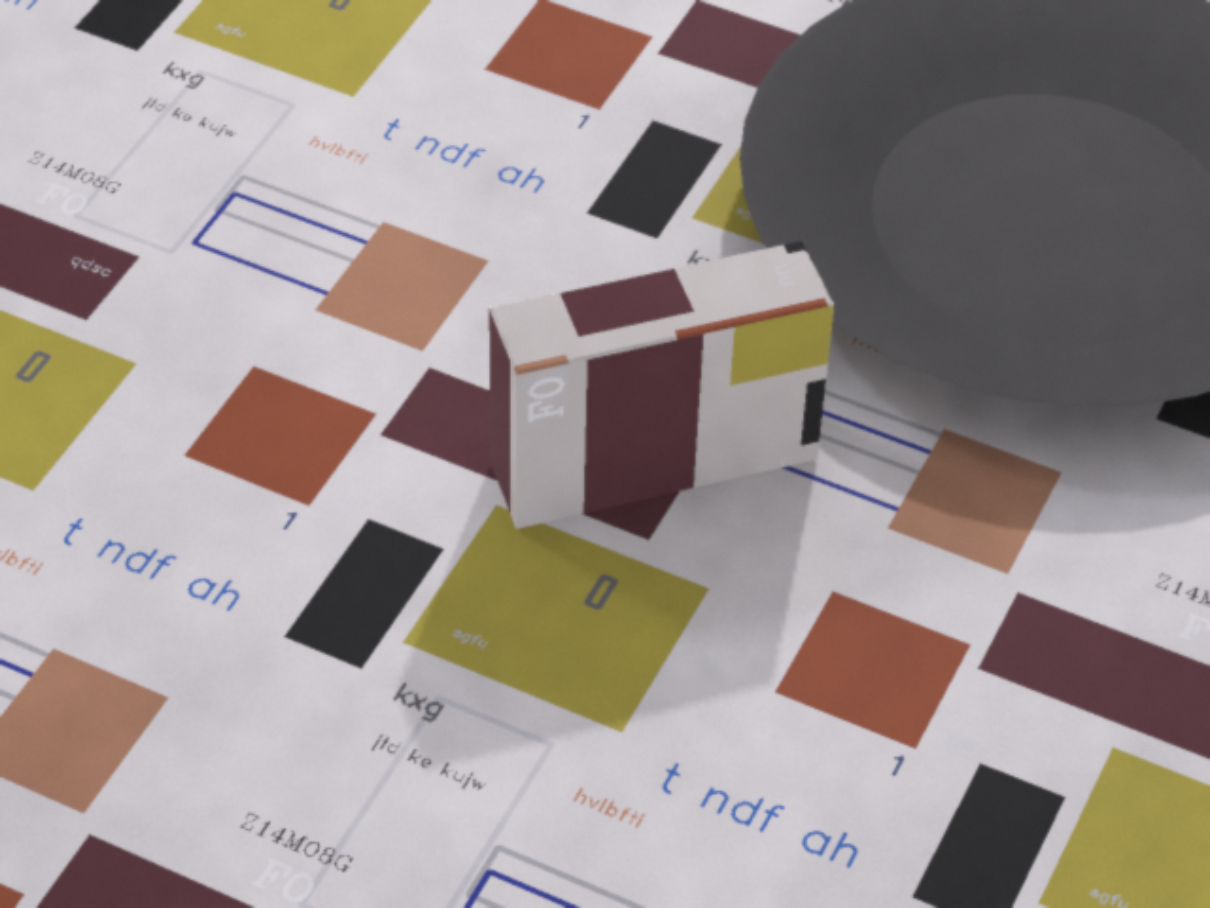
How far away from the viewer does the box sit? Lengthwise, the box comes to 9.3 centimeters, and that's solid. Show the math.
True size = 9.3 cm (given)
Edges: (491, 421), (829, 348)
Apparent size = sqrt((829 - 491)^2 + (421 - 348)^2) = 346 px
Focal length ≈ 3180 px
Depth = focal length * true size / apparent size = 3180 * 9.3 / 346 = 85.5 cm
